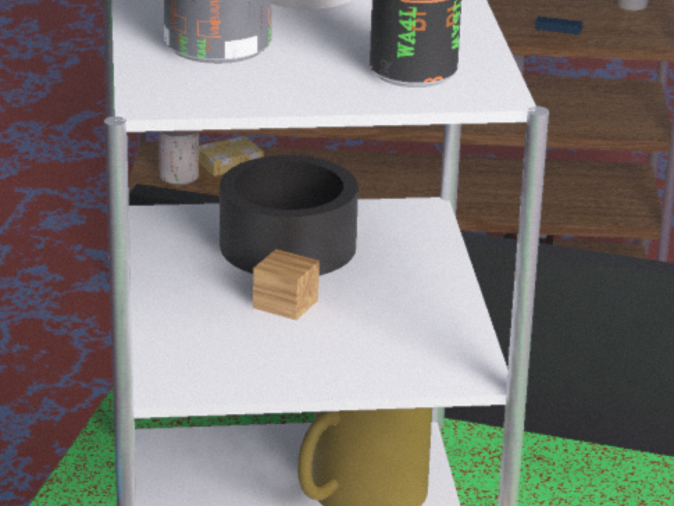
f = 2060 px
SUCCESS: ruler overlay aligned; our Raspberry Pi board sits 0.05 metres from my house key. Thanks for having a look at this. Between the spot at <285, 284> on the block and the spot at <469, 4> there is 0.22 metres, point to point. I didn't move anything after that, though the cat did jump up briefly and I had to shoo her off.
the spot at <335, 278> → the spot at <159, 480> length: 0.24 metres
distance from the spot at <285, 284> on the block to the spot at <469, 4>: 0.22 metres
